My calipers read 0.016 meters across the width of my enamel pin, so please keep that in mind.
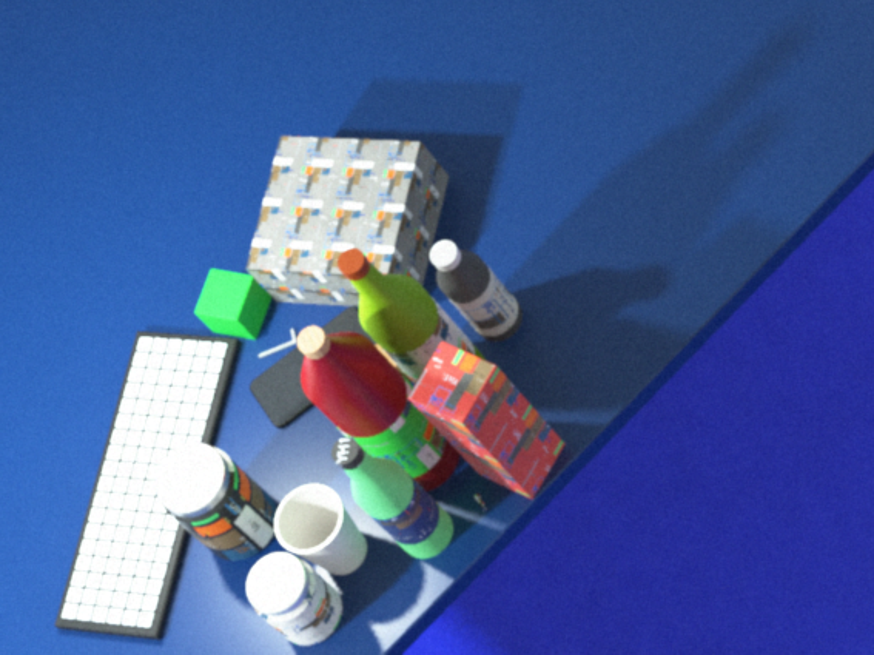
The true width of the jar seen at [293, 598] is 0.07 meters.
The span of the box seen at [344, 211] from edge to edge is 0.2 meters.
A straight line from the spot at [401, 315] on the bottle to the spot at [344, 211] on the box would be 0.26 meters long.
